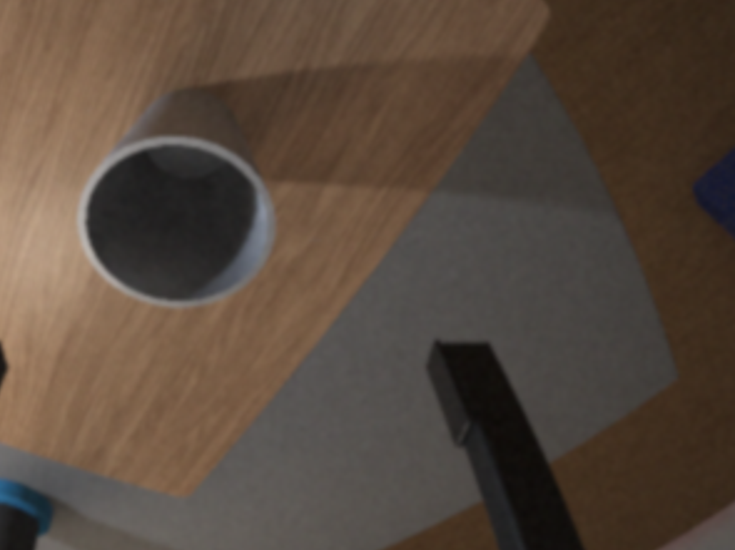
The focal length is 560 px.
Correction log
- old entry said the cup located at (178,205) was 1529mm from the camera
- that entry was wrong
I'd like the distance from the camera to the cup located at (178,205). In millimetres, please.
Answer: The camera is 260mm from the cup located at (178,205).
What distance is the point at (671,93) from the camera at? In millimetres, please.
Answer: 1370mm from the camera.
